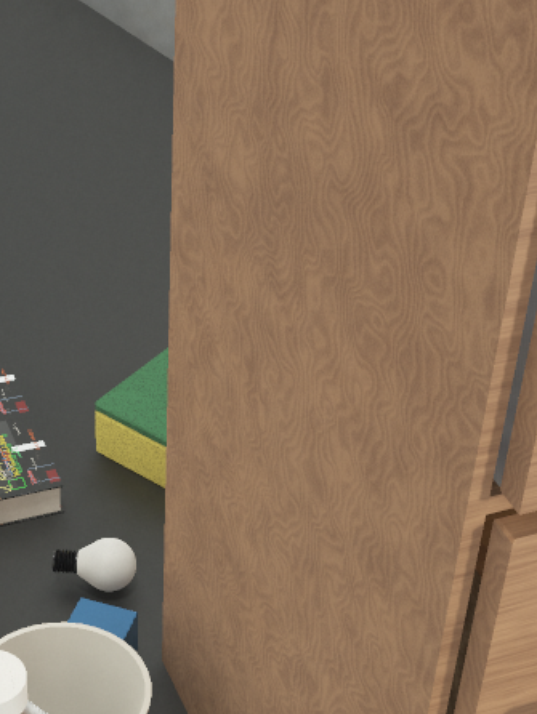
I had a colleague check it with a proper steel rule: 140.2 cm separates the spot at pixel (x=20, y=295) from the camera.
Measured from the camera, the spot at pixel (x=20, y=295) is 140.2 cm away.
